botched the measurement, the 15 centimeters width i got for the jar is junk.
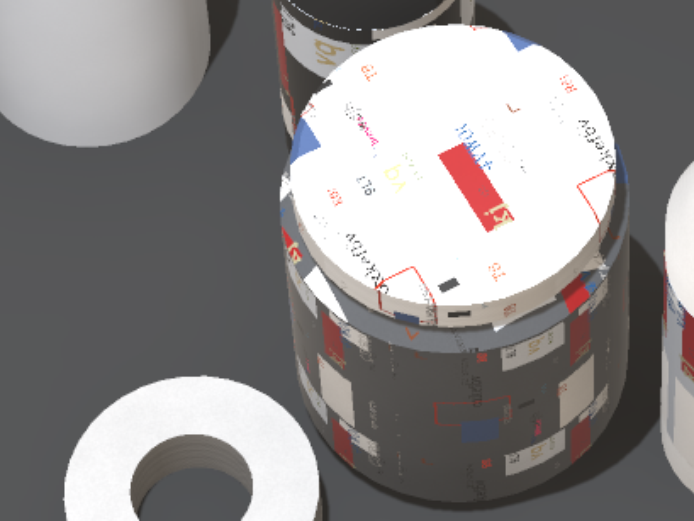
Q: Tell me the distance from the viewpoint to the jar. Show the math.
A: Physical span ~ 8.6 cm
Endpoints: (285, 263), (628, 263)
Span in the image = 628 - 285 = 343 px
Focal length ~ 4990 px
Distance = focal length * physical span / span in the image = 4990 * 8.6 / 343 = 125.1 cm
